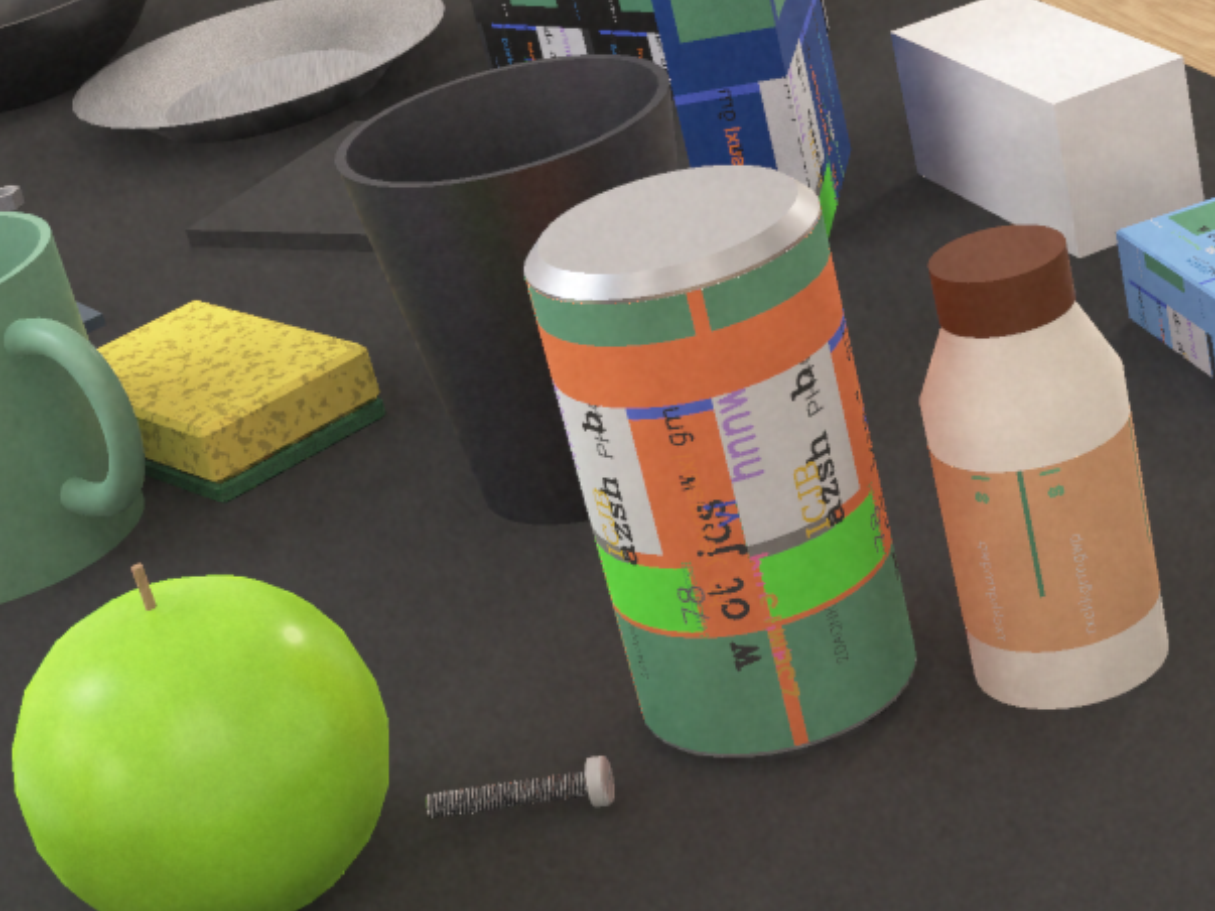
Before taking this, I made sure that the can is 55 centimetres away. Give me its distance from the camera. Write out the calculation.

Distance from the camera ≈ 55.0 cm, as given
There's nothing to calculate: the depth is 55.0 cm.
